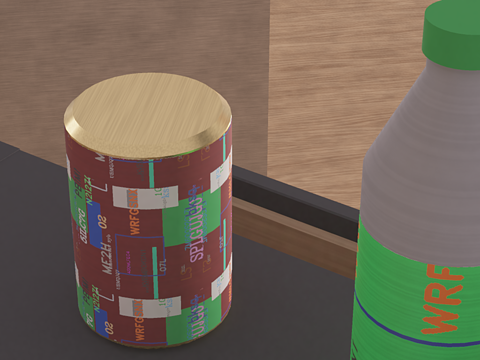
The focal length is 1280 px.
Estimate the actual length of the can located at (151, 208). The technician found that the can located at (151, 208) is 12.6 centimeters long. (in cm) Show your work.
Real span = 12.6 cm (your figure)
No estimate is needed, so the answer is 12.6 cm.
